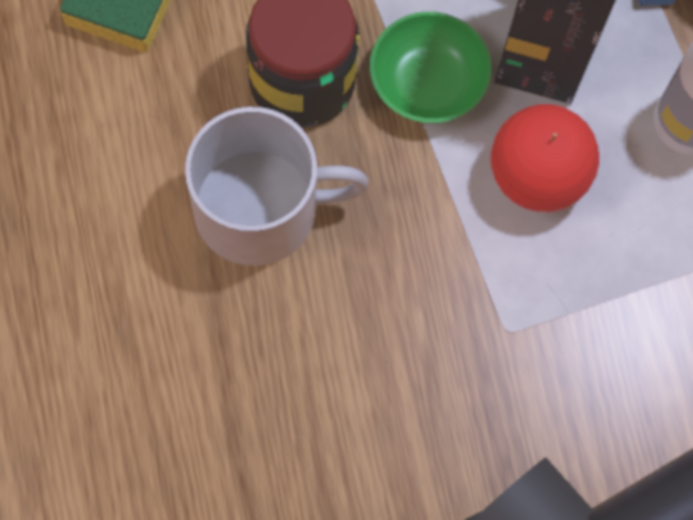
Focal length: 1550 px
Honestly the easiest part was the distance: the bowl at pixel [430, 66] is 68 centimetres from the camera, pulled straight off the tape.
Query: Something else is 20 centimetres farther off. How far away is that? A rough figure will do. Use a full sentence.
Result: That would be 88 centimetres.
